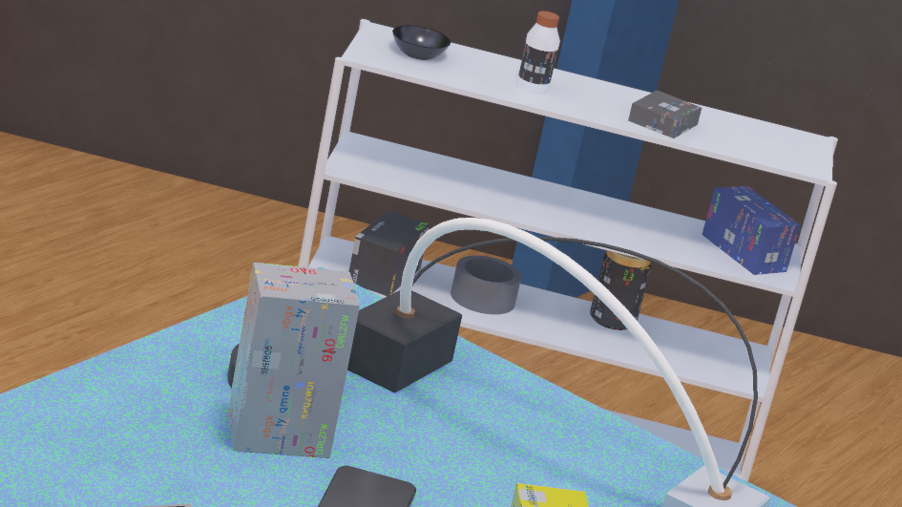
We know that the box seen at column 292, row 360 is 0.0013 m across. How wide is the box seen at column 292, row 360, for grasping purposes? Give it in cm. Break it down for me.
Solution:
0.0013 m can't be right, so I'll go by the picture.
Distance ≈ 209.3 cm
Edges: (237, 352), (346, 370)
Size in the image = √((346 - 237)² + (370 - 352)²) = 110 px
Focal length ≈ 2240 px
True size = distance × size in the image / focal length = 209.3 × 110 / 2240 = 10.3 cm
